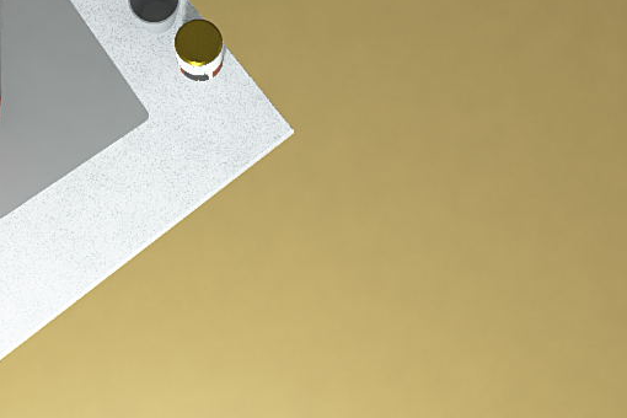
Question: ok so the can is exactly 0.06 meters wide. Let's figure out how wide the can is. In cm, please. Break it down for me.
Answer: Physical span = 6.0 cm (from the question)
No estimate is needed, so the answer is 6.0 cm.
